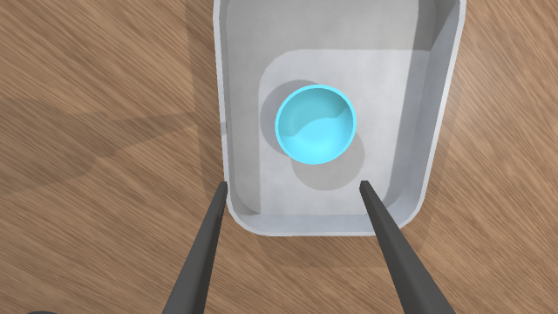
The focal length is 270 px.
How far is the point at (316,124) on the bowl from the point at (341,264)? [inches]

7.3 inches.

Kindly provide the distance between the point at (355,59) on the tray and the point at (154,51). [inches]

7.2 inches.

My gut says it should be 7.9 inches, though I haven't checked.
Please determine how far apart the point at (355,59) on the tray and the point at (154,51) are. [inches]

7.2 inches.

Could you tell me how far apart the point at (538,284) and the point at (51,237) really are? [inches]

24.1 inches.

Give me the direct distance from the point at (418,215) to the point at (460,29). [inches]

7.7 inches.

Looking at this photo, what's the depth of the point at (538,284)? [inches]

13.8 inches.

